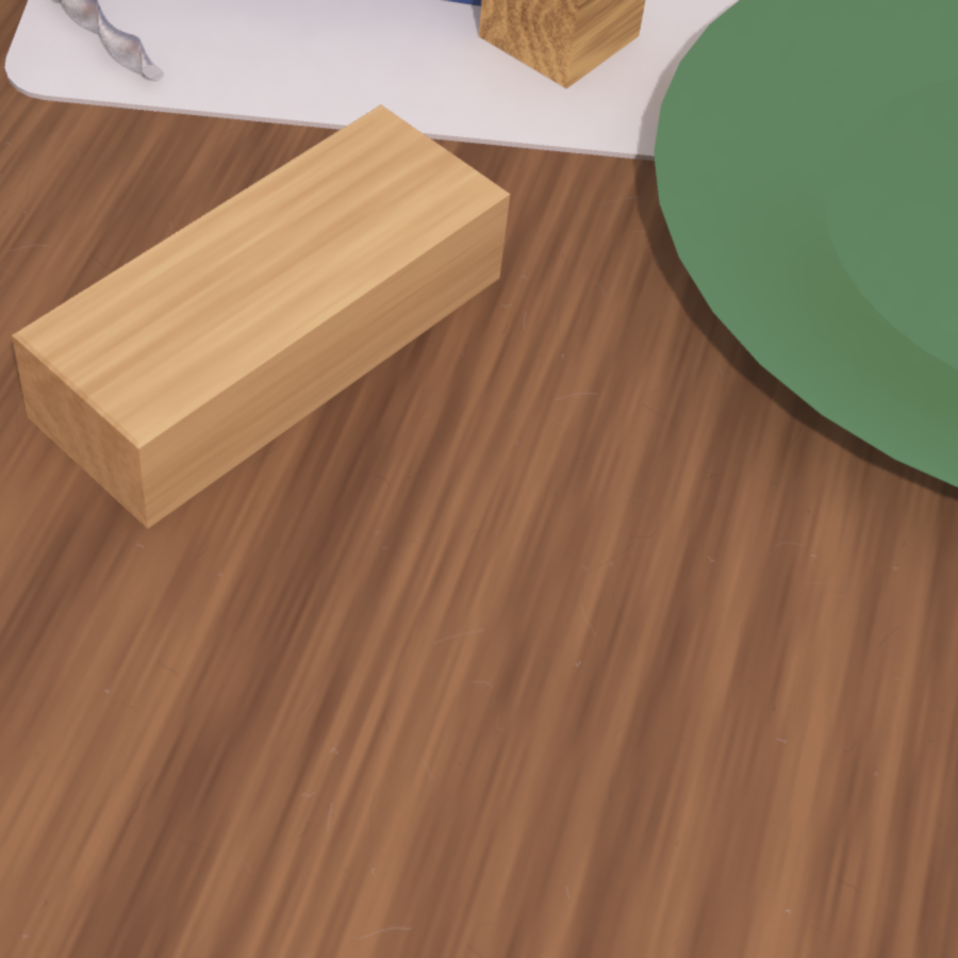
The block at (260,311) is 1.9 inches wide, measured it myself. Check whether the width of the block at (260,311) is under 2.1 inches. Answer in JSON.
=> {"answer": true}
